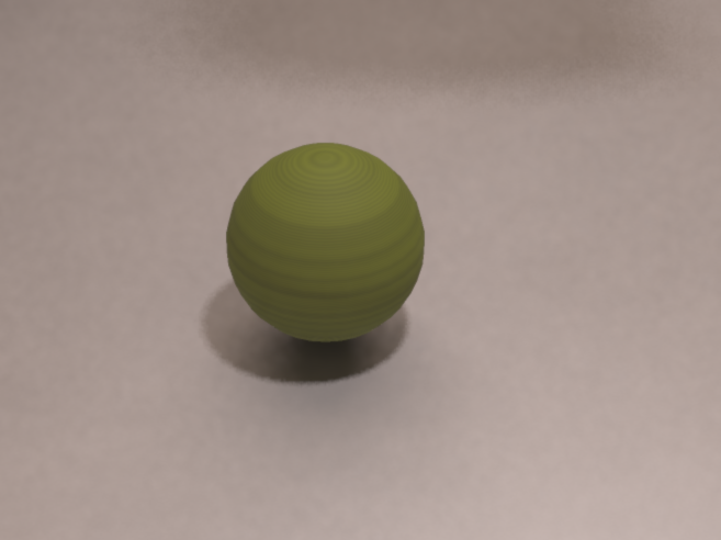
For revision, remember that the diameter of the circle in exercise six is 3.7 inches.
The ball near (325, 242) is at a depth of 18.7 inches.
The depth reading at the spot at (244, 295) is 19.6 inches.
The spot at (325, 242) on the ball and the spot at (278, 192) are 0.8 inches apart.
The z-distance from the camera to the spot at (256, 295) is 19.3 inches.
